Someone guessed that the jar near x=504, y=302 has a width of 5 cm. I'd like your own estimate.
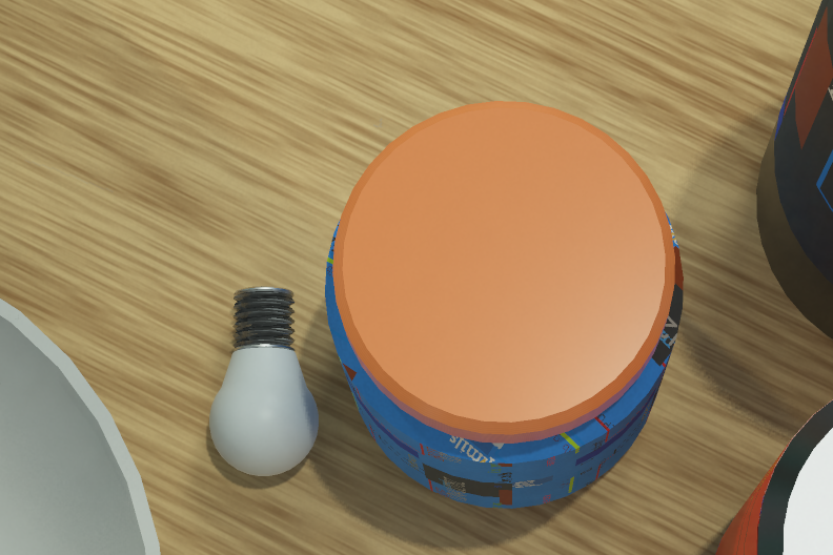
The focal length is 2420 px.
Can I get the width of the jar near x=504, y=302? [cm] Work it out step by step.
Depth ≈ 46.7 cm
Endpoints: (340, 358), (677, 246)
Apparent size = √((677 − 340)² + (358 − 246)²) = 355 px
Real size = depth × apparent size / focal length = 46.7 × 355 / 2420 = 6.9 cm
